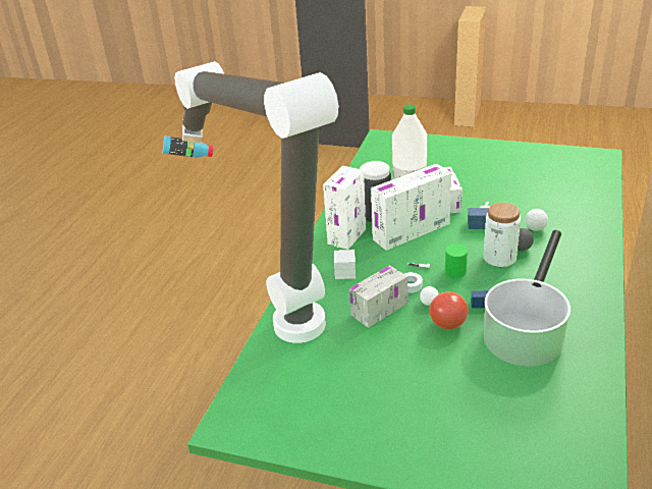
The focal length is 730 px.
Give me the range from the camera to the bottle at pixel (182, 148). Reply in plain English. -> The scene depth at the bottle at pixel (182, 148) is 6.1 feet.
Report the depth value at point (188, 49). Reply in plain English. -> The scene depth at point (188, 49) is 16 feet.
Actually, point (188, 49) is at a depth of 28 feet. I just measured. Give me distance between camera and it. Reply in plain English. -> The range from the camera to point (188, 49) is 28 feet.
